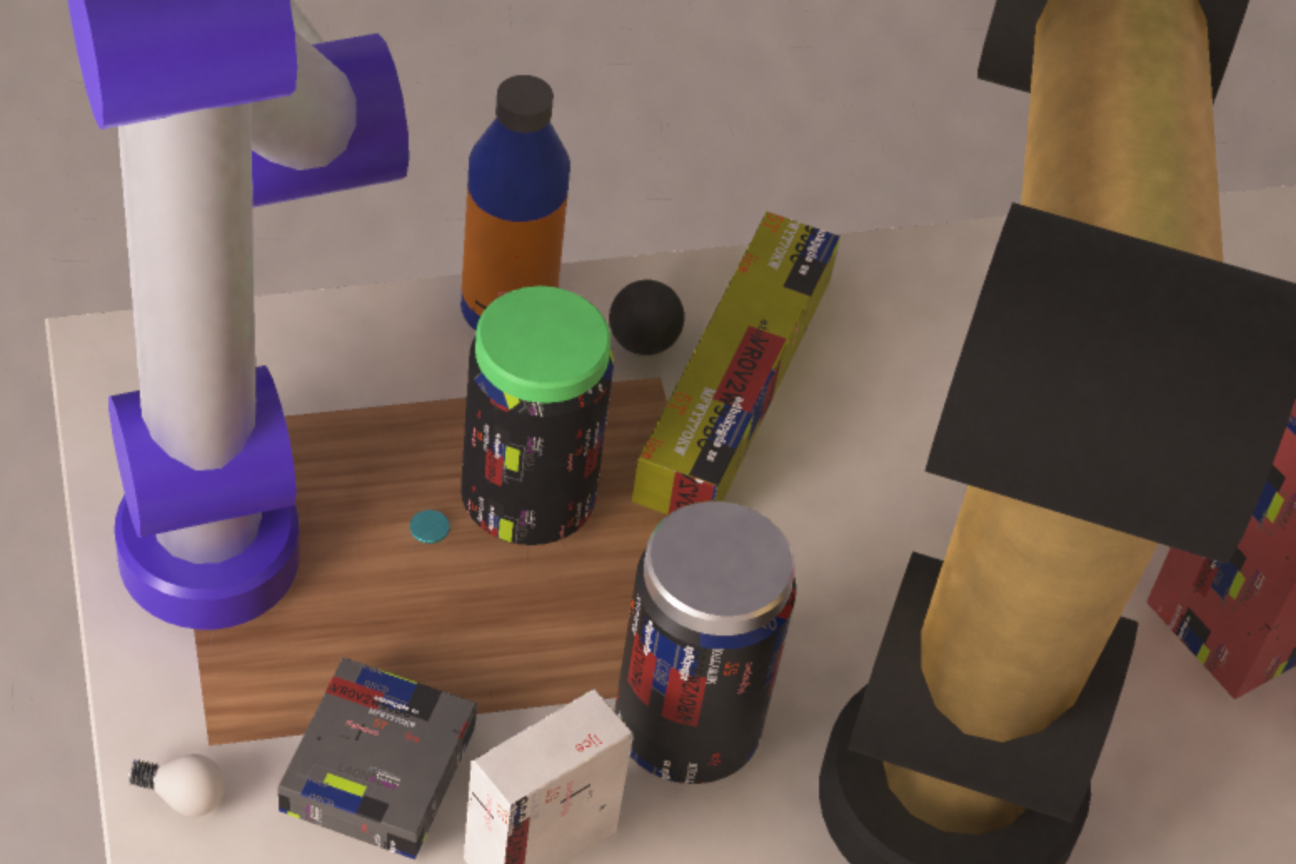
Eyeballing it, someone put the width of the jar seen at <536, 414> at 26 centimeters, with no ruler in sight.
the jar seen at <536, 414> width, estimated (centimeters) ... 7
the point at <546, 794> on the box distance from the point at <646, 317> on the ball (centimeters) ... 35
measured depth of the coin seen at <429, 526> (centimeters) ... 141
